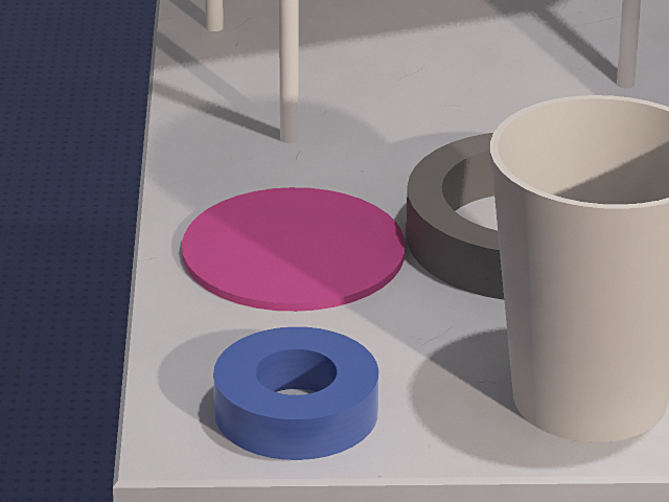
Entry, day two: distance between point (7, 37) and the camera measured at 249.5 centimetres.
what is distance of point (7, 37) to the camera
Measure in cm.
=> 249.5 centimetres
